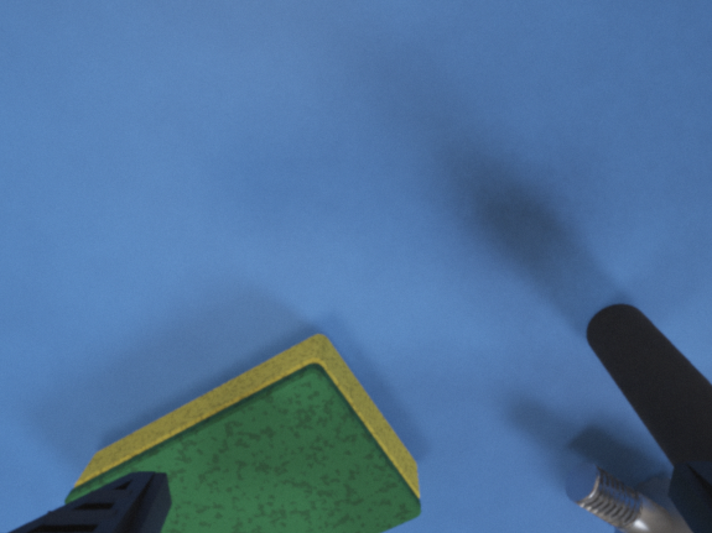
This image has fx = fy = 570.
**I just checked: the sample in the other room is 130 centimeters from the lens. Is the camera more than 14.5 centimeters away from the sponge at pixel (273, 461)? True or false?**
true

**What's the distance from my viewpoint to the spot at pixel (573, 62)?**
around 17.1 centimeters

